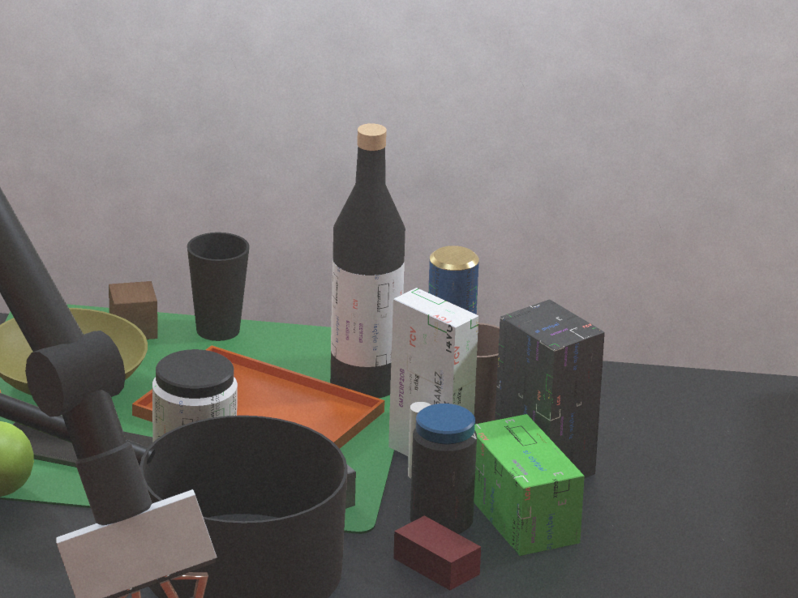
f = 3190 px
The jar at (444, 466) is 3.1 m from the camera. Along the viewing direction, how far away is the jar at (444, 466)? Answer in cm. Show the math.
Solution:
Distance from the camera ≈ 310.0 cm, as given
Answer: 310.0 cm
